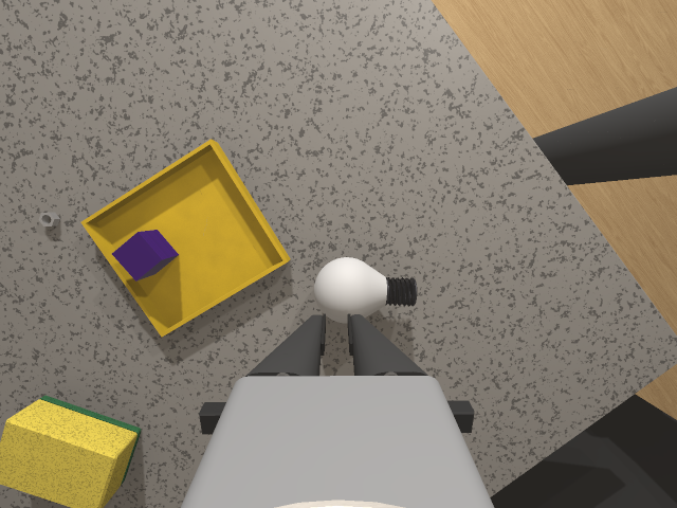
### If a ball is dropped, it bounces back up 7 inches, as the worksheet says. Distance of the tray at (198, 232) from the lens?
12.2 inches

